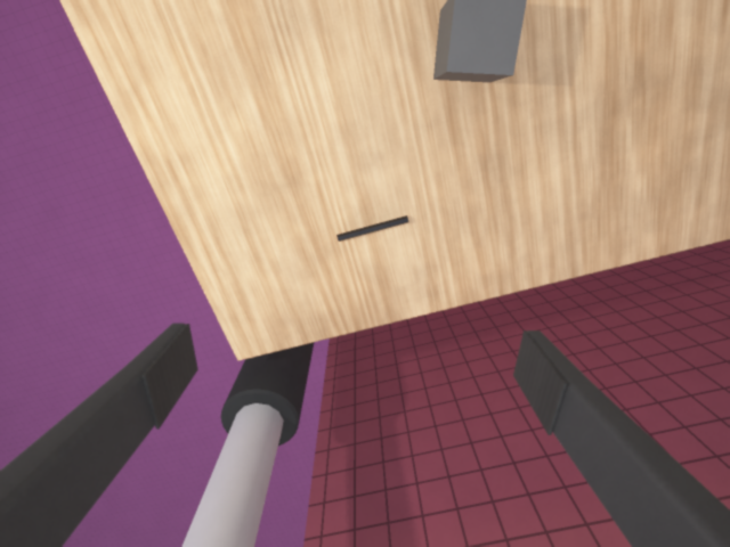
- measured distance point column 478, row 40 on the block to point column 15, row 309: 61.9 in
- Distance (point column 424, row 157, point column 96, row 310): 51.4 in
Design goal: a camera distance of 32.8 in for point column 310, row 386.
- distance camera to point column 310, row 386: 52.6 in
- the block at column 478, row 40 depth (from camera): 9.9 in
